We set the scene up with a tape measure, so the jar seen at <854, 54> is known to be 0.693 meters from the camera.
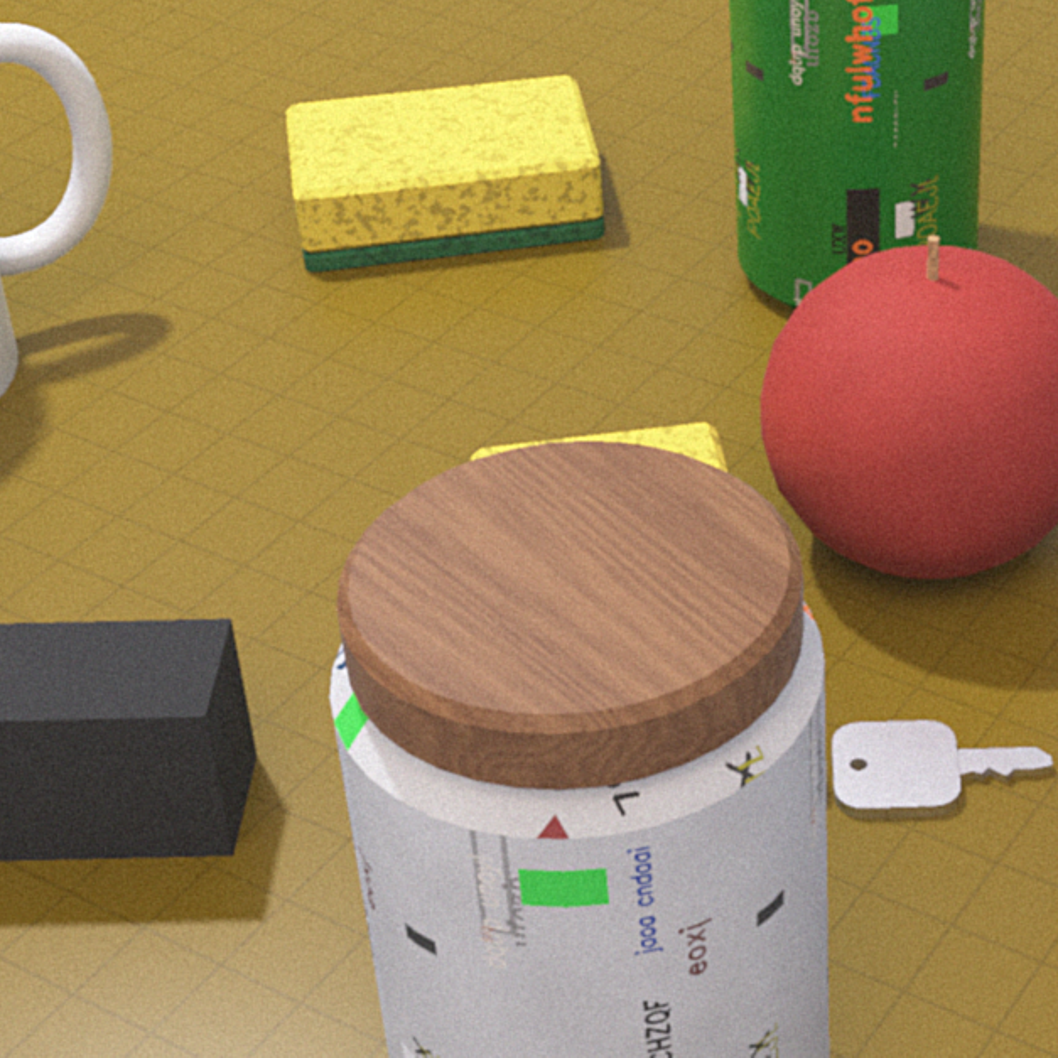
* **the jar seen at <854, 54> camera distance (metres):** 0.693
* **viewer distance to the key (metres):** 0.588
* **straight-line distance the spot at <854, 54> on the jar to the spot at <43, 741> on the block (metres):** 0.287
